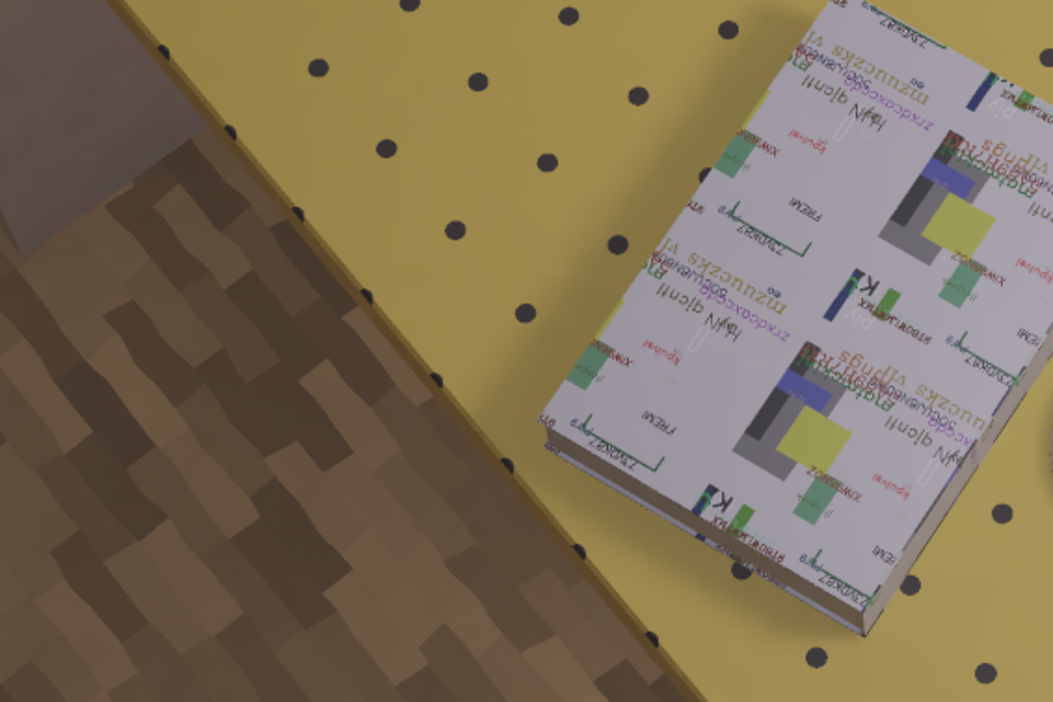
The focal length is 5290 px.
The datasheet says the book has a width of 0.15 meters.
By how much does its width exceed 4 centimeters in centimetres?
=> 11 centimeters
